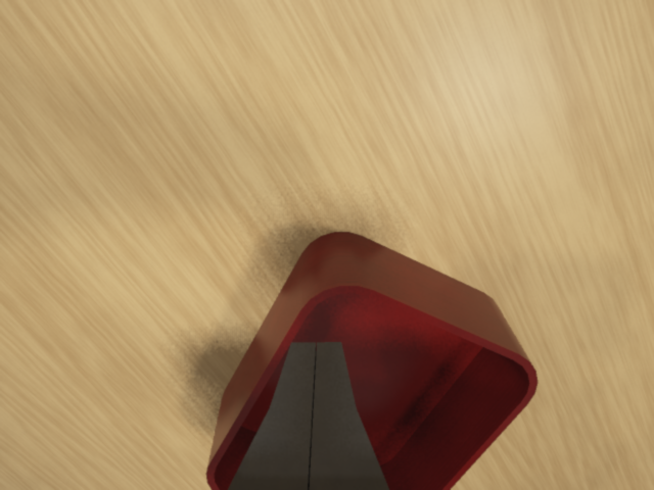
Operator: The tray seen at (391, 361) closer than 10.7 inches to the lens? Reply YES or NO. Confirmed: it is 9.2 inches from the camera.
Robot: YES
